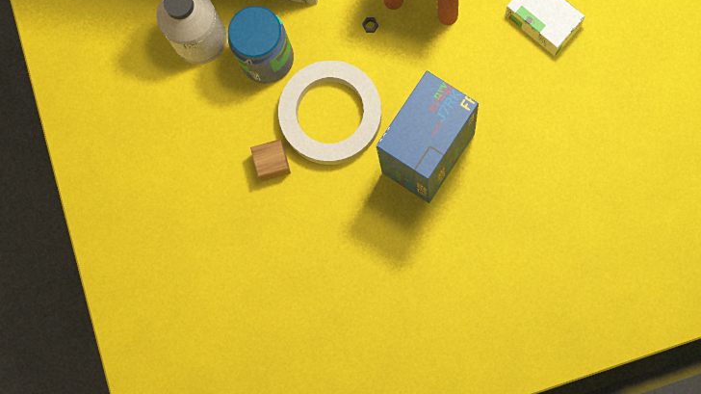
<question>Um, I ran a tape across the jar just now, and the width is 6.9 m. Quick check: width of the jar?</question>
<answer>Roughly 0.06 m. The 6.9 m figure must have the wrong number or unit.</answer>
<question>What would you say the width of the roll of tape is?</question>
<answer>0.11 m.</answer>
